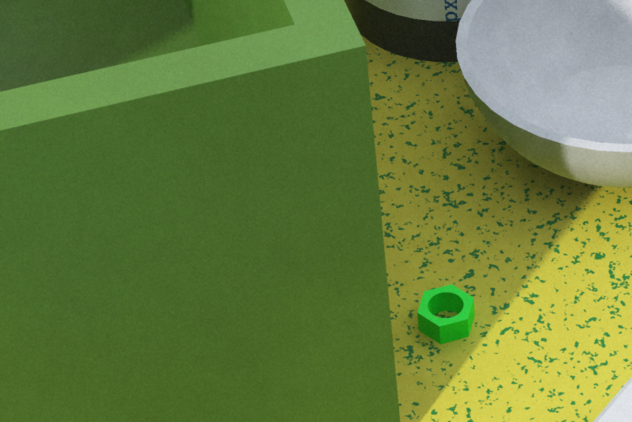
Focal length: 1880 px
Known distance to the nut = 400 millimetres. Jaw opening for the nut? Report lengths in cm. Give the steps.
Depth: about 40.0 cm (as stated)
Edges: (418, 321), (474, 307)
Apparent span = sqrt((474 - 418)^2 + (321 - 307)^2) = 58 px
Actual span = depth * apparent span / focal length = 40.0 * 58 / 1880 = 1.2 cm
